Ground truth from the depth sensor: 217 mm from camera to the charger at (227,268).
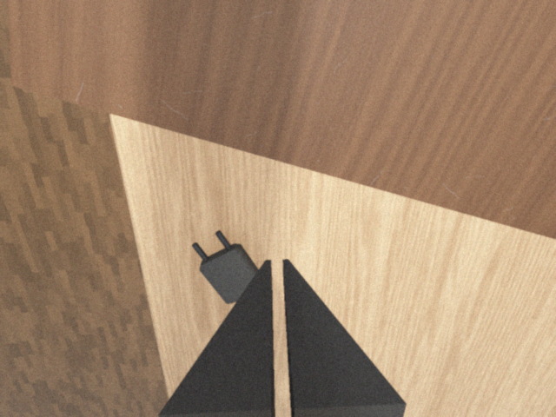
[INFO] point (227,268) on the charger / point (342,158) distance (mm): 107
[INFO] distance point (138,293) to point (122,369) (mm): 503
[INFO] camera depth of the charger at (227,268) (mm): 217
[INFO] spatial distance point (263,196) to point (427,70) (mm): 123
